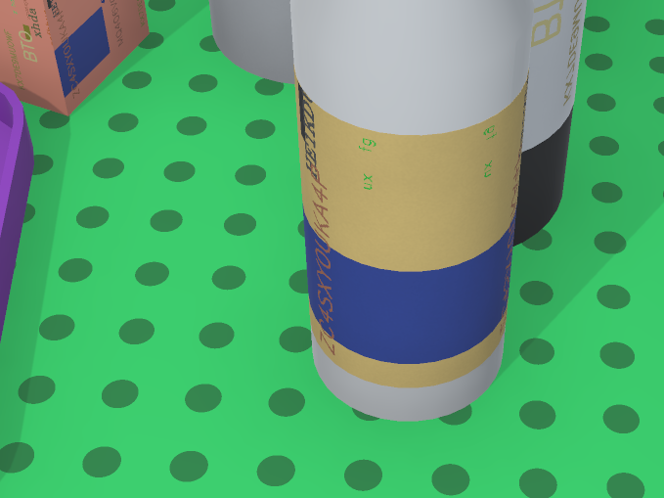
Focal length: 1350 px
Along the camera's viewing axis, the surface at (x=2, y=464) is 37.6 centimetres out.
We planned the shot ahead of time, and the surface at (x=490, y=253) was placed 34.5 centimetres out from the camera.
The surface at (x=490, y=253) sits 34.5 centimetres from the camera.
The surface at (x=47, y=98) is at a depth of 47.9 centimetres.
